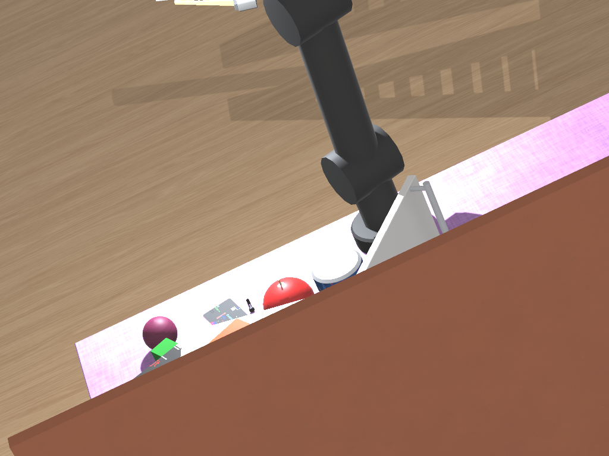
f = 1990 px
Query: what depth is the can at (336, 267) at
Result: 3.19 m
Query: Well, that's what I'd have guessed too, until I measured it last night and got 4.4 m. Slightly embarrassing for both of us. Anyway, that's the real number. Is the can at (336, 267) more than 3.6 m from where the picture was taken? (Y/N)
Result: Y
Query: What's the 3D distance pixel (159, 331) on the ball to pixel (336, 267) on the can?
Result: 0.42 m
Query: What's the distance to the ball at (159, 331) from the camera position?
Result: 4.42 m
